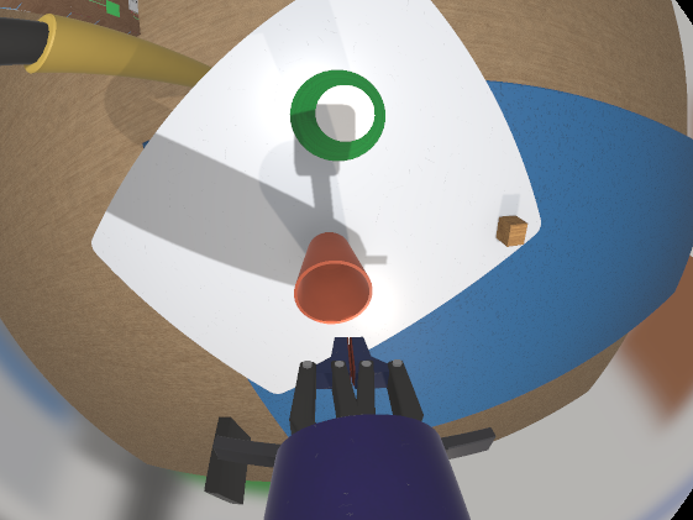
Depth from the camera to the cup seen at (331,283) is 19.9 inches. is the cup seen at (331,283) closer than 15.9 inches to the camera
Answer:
no
